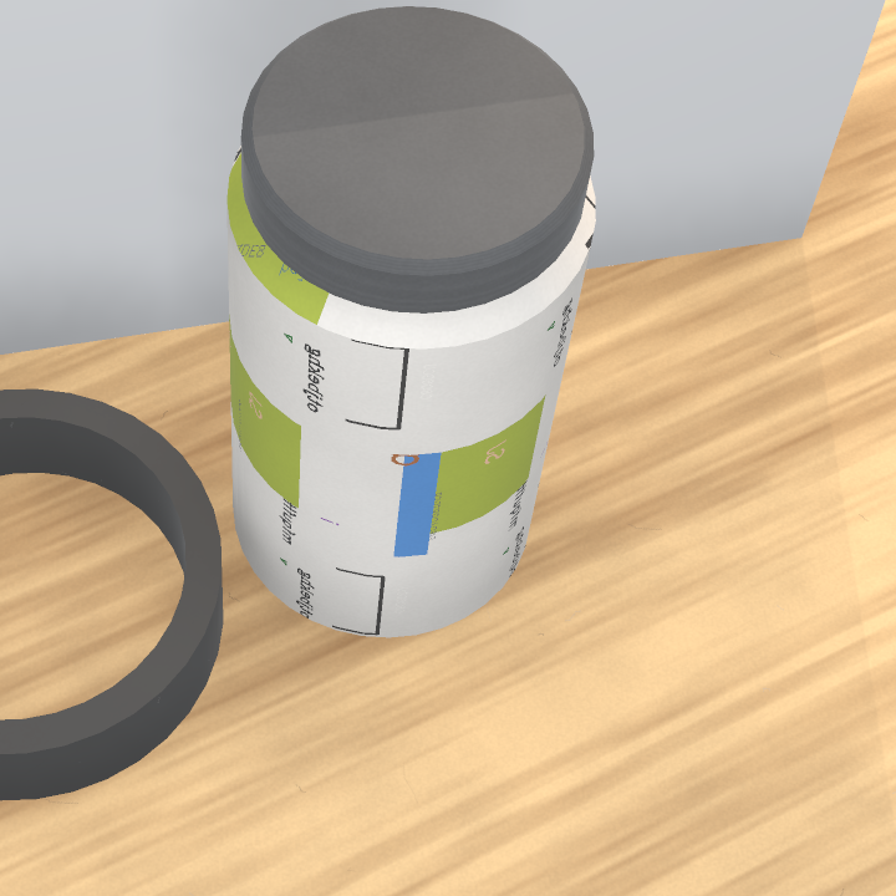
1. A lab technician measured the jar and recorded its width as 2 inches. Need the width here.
2 inches
